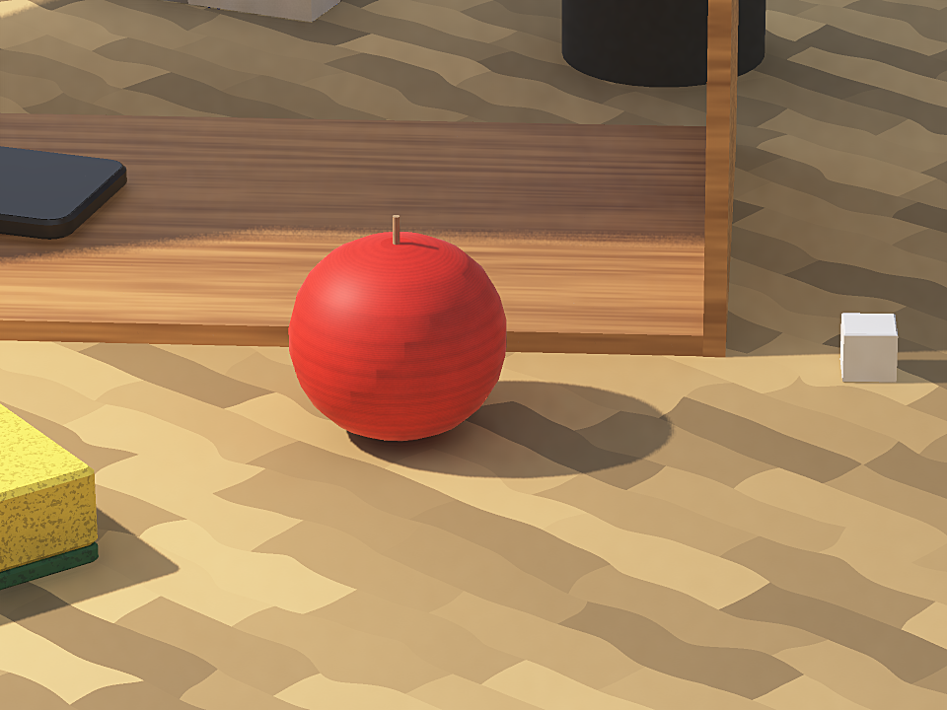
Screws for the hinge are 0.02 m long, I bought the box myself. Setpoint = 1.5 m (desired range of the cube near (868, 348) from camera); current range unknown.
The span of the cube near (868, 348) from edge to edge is 0.02 m.
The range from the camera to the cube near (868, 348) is 1.55 m.
